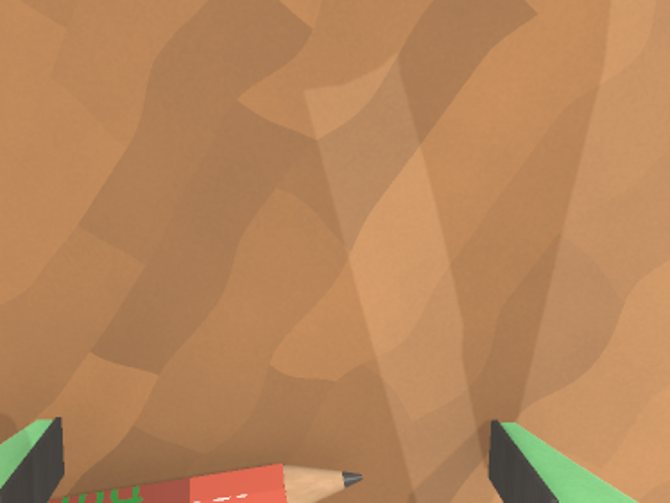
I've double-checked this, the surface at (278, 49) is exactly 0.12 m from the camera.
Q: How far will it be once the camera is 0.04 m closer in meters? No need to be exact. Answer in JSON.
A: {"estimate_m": 0.08}
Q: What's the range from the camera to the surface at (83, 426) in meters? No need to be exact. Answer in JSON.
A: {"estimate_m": 0.13}
